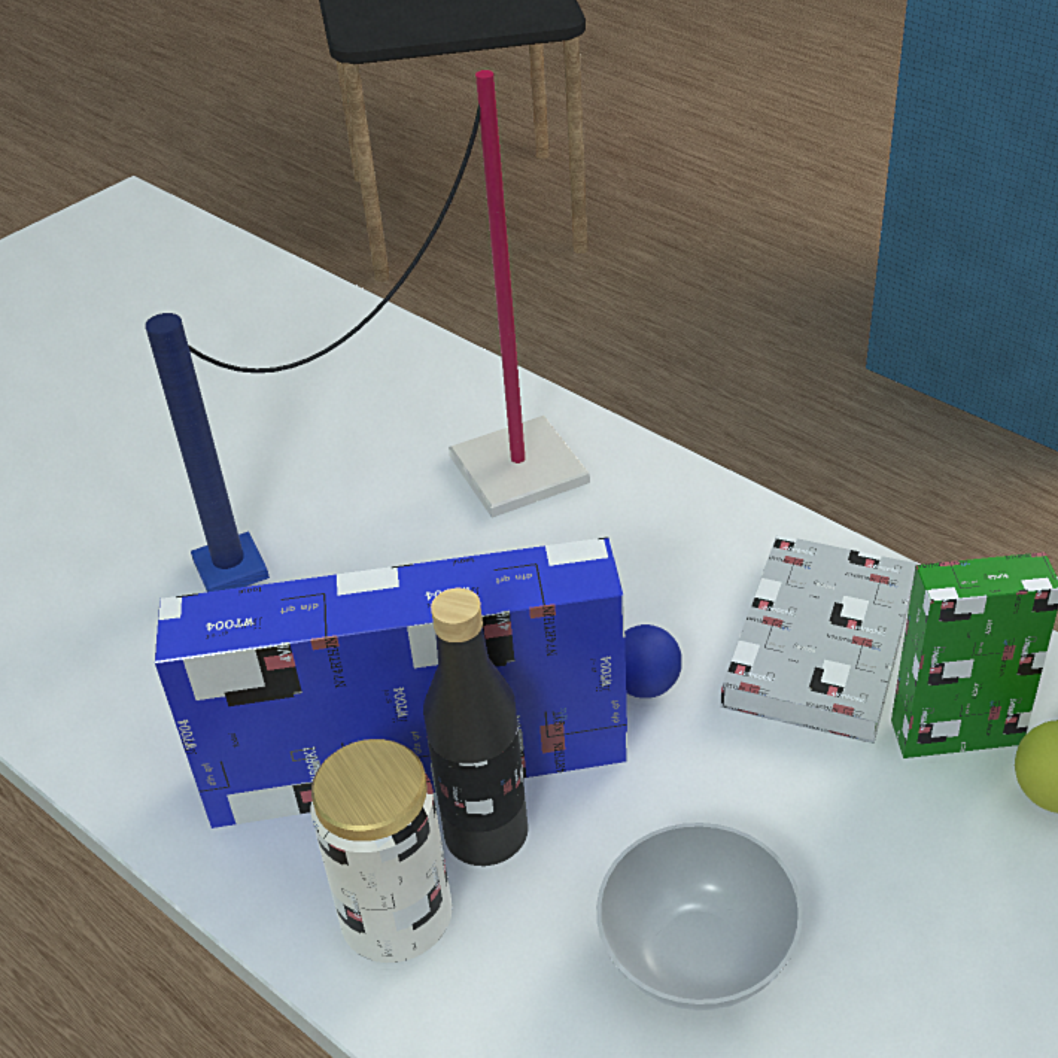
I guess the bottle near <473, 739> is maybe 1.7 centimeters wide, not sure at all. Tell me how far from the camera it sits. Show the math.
True size ≈ 5.7 cm
Edges: (427, 732), (515, 722)
Apparent size = √((515 − 427)² + (732 − 722)²) = 89 px
Focal length ≈ 1460 px
Distance = focal length × true size / apparent size = 1460 × 5.7 / 89 = 93.5 cm
